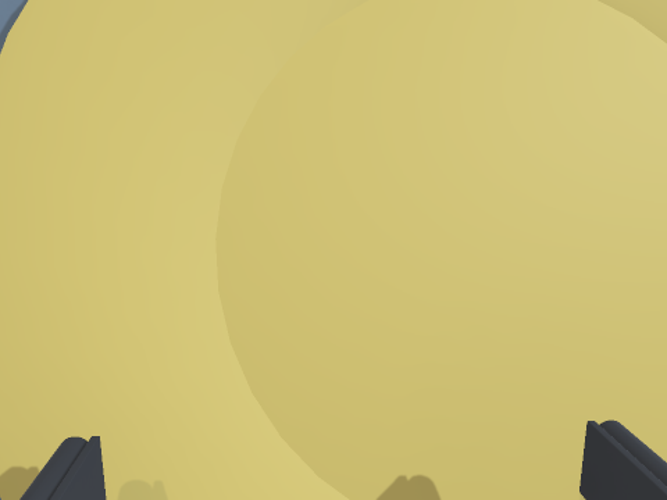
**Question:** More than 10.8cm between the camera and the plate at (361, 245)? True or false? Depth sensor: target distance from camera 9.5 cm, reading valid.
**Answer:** false

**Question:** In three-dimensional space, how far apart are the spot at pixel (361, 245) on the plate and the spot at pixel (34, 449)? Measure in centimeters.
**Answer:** I get 6.2cm.

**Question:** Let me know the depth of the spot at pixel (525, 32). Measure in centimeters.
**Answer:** That's 10.3cm.

